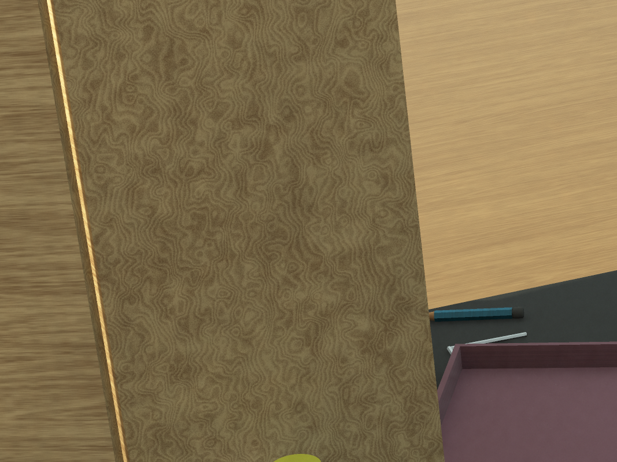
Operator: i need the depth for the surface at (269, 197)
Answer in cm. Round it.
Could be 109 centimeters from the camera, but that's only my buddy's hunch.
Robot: 120 centimeters
